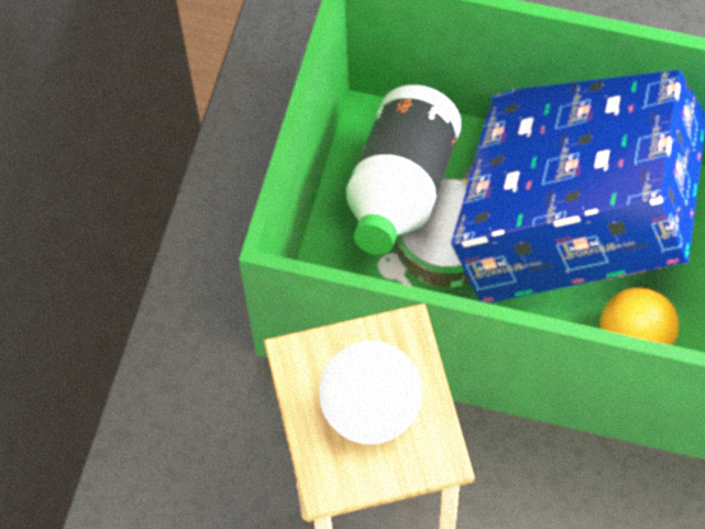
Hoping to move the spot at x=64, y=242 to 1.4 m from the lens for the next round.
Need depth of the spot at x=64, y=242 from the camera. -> 1.882 m
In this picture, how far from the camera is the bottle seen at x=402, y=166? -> 1.365 m
